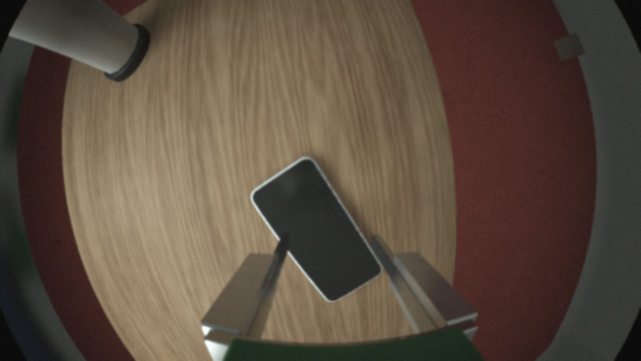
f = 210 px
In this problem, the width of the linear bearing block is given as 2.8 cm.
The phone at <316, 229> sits 21.1 cm from the camera.
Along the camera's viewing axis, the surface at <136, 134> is 19.7 cm out.
